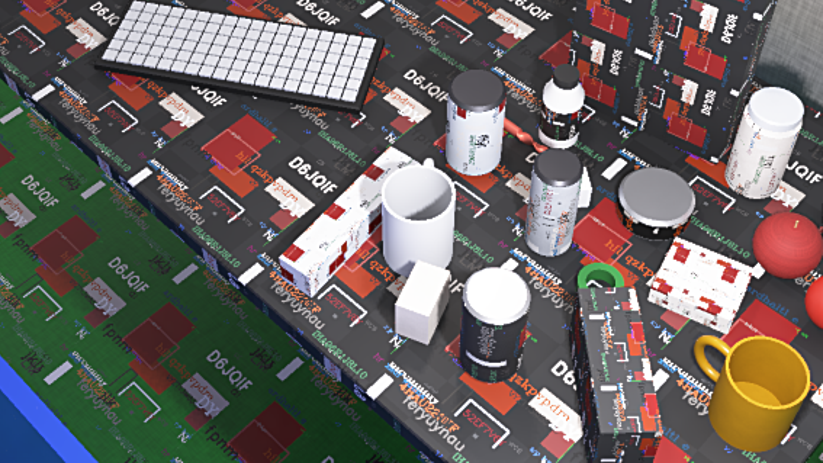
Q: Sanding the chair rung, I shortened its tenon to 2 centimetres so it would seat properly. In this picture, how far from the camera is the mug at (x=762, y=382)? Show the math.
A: Actual size ≈ 8.6 cm
Edge pixels: (713, 393), (805, 395)
Apparent size = √((805 − 713)² + (395 − 393)²) = 92 px
Focal length ≈ 1180 px
Distance = focal length × actual size ÷ apparent size = 1180 × 8.6 ÷ 92 = 110.3 cm
